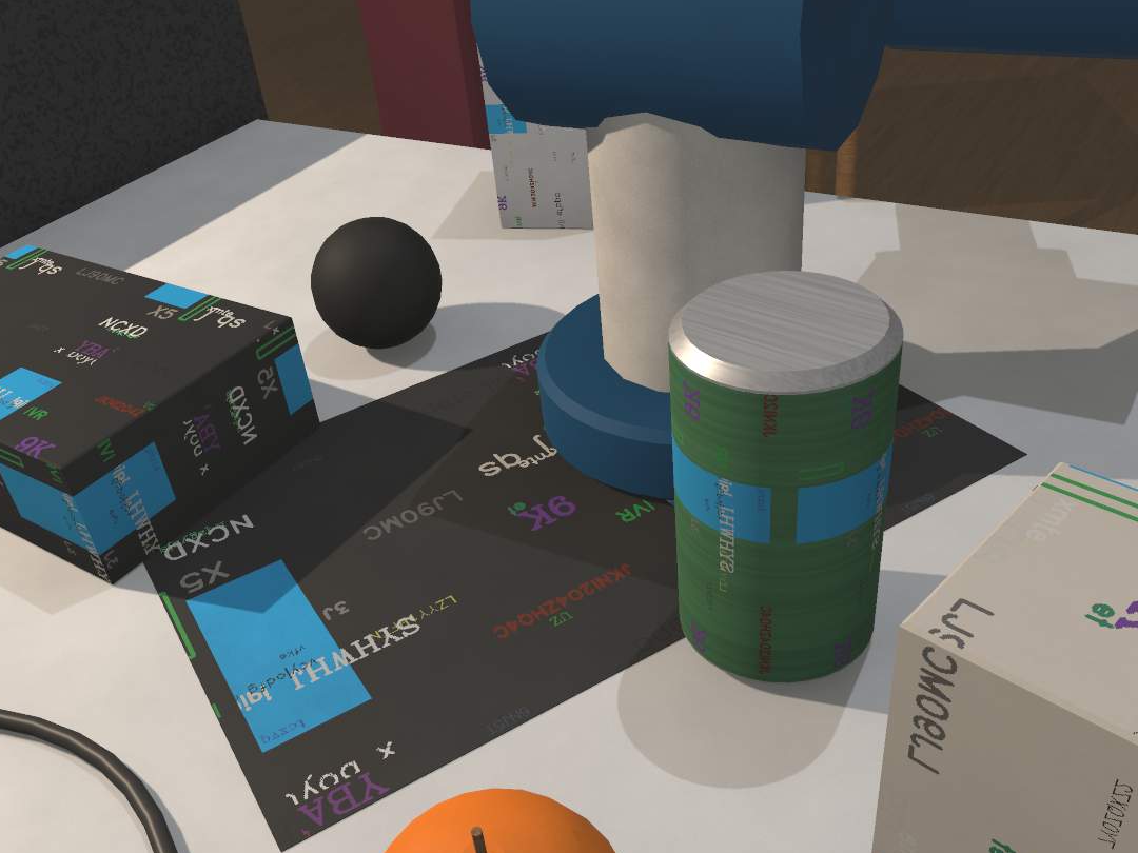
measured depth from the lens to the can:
12.3 inches
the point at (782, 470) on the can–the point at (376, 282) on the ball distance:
11 inches
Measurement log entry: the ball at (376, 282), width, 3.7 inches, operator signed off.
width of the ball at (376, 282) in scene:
3.7 inches
